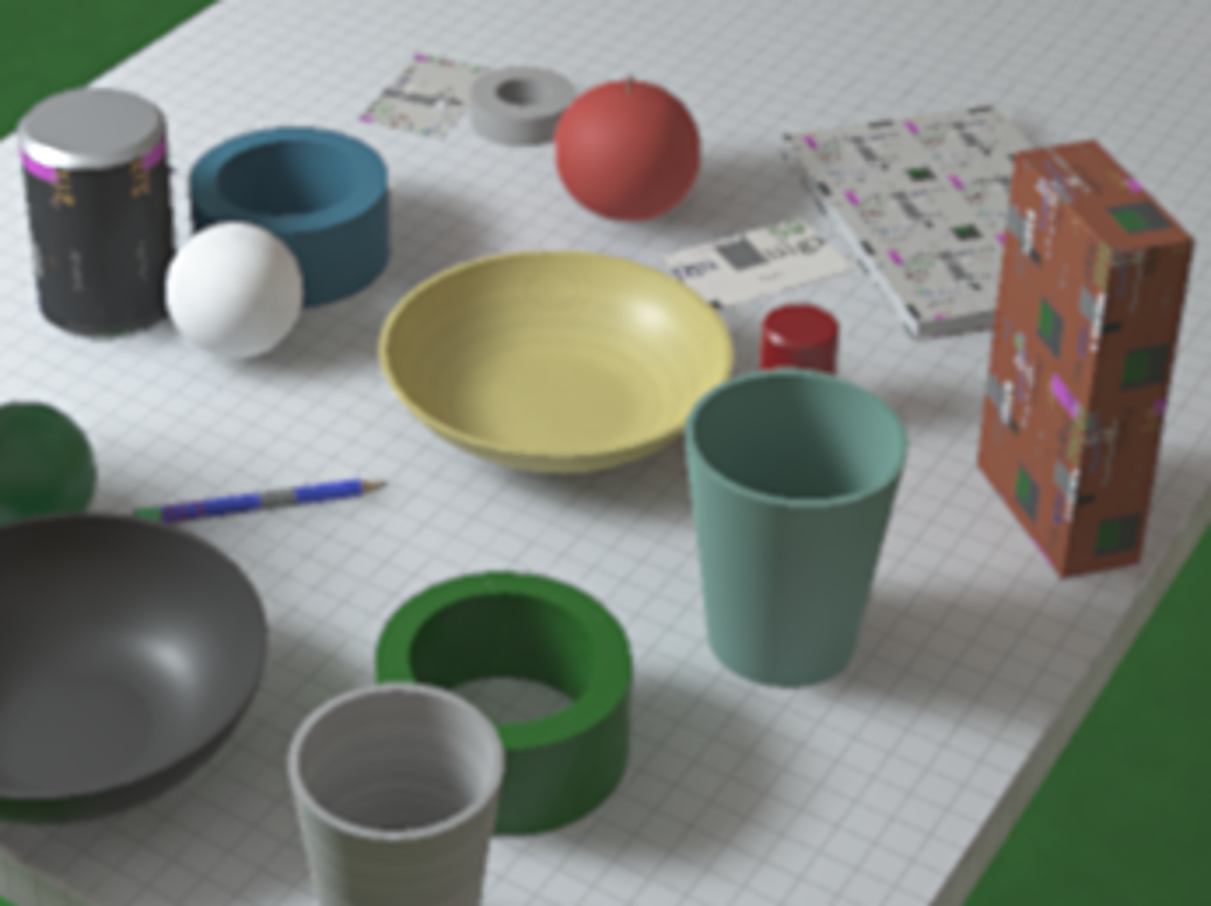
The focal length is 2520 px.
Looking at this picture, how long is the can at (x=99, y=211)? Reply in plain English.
It's about 12.6 centimetres long.
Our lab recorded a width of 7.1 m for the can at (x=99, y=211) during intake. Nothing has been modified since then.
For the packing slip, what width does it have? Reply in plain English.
7.1 m can't be right. It looks like about 7.1 centimetres.
